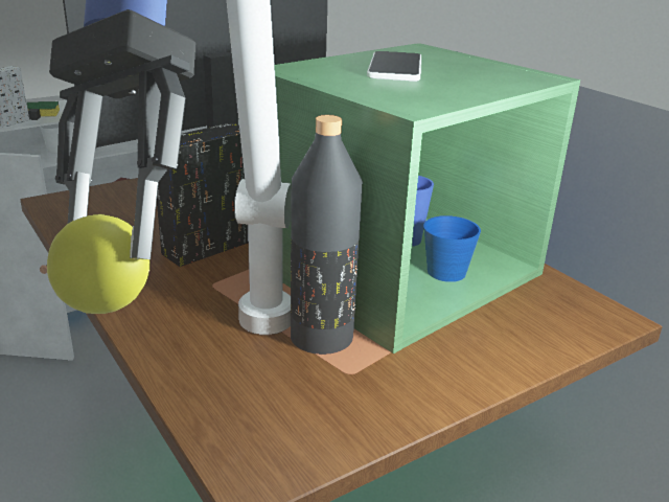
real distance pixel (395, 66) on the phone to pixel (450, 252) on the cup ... 287 millimeters.
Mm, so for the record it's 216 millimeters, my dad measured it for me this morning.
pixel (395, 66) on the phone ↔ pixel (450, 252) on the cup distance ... 216 millimeters.
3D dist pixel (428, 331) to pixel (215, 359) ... 223 millimeters.
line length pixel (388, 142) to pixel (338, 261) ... 121 millimeters.
